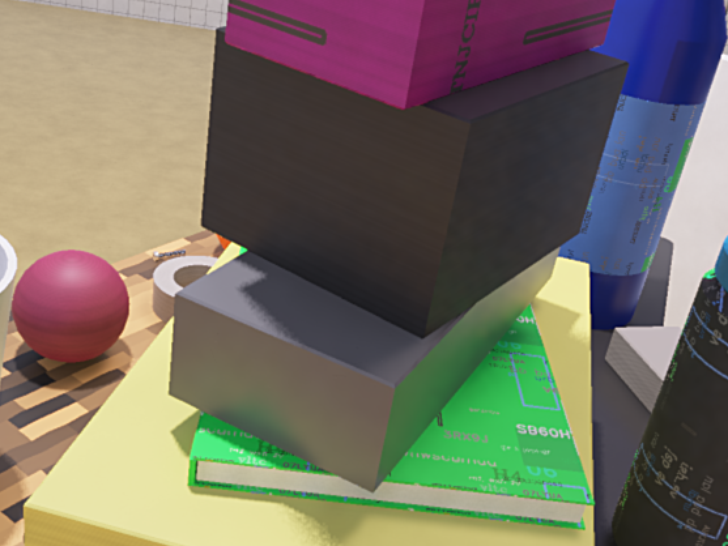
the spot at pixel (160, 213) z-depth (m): 2.072
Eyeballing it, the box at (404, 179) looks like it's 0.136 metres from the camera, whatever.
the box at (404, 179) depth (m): 0.27
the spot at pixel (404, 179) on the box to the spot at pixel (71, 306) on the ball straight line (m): 0.238
